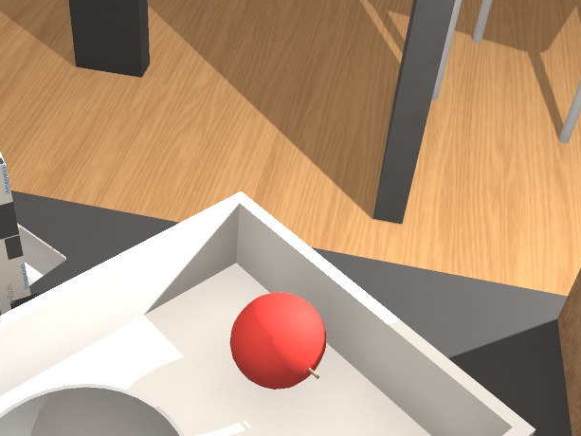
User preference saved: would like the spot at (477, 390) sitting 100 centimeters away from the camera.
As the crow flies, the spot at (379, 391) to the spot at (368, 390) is 0.9 centimeters.
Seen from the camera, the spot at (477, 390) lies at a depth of 58.4 centimeters.
